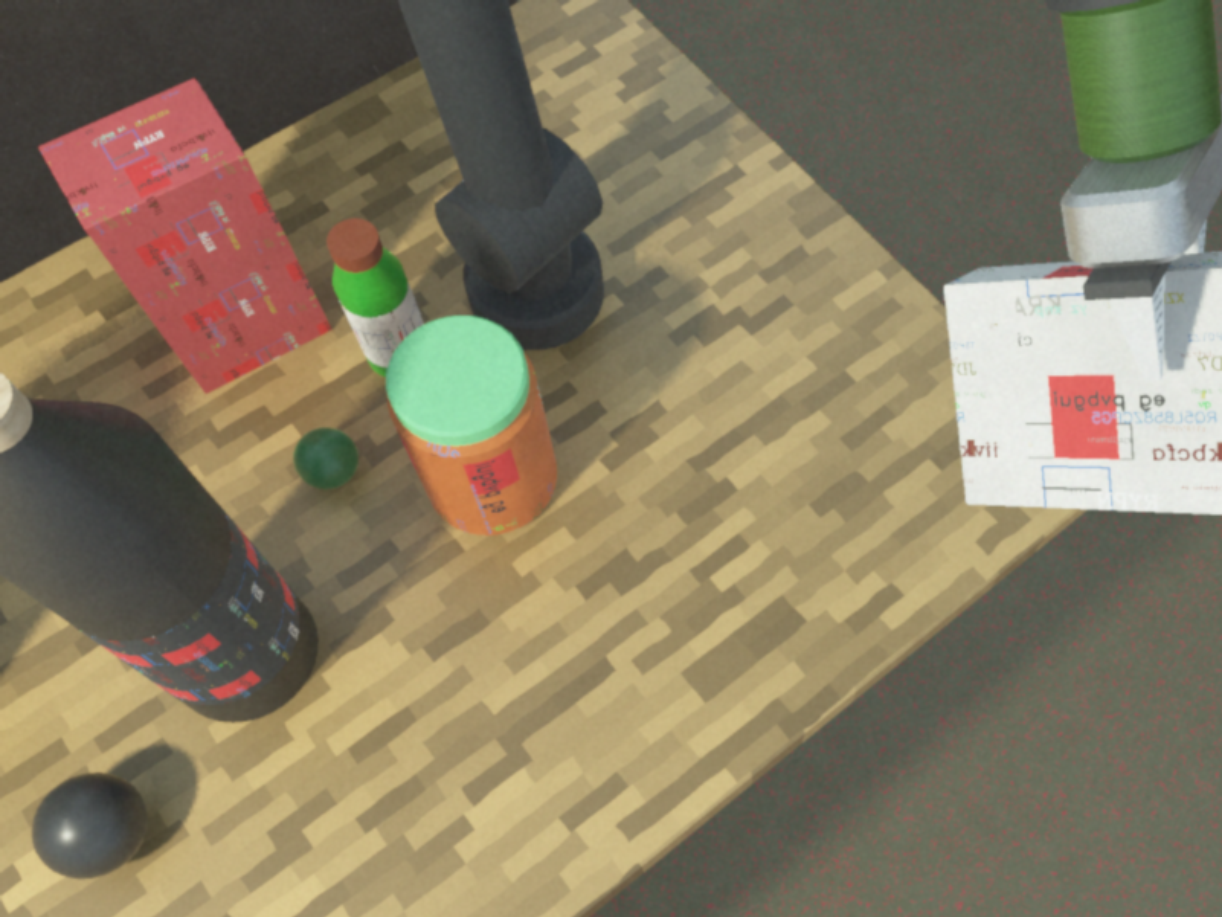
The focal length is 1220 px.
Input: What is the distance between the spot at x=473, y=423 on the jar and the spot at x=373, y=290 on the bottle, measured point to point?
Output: 14.1 cm
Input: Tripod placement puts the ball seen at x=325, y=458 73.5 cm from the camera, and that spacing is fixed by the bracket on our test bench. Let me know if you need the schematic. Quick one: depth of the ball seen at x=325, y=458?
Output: 73.5 cm
